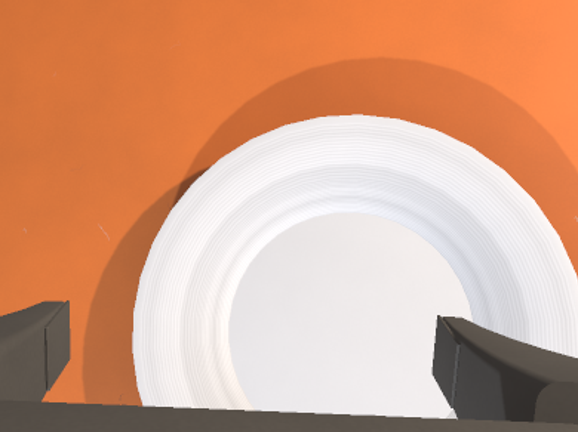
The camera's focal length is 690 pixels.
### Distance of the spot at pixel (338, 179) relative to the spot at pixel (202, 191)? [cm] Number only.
5.4

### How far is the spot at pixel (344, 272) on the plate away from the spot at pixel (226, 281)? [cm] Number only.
4.7

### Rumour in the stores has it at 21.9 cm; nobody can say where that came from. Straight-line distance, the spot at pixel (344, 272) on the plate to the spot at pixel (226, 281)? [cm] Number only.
4.7

